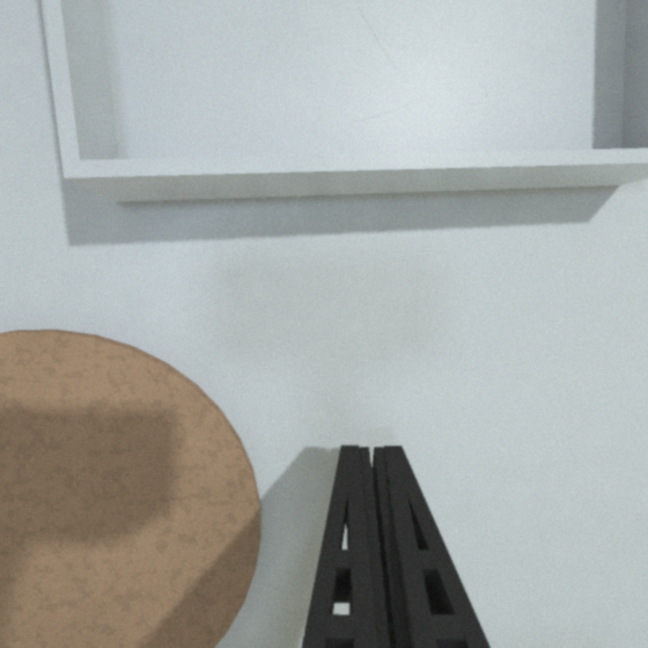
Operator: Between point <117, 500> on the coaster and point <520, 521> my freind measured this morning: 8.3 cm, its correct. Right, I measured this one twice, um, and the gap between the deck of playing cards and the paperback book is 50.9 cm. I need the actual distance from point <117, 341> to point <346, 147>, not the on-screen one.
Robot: approx. 5.4 cm
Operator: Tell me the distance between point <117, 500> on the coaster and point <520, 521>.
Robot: 8.3 cm
